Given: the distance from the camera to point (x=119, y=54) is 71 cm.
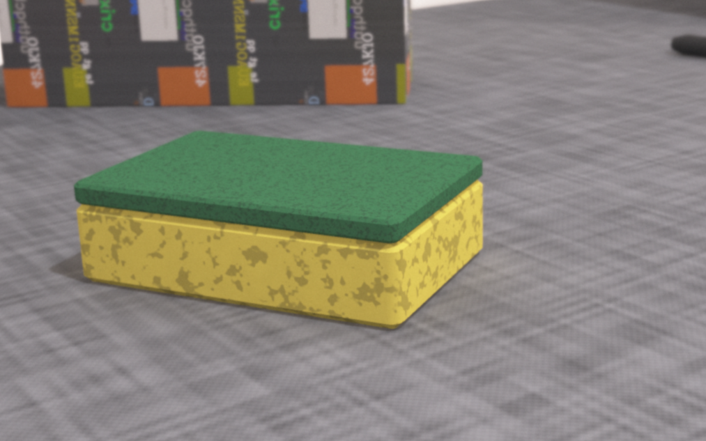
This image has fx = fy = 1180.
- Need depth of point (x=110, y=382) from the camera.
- 36 cm
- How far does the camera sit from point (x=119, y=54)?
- 71 cm
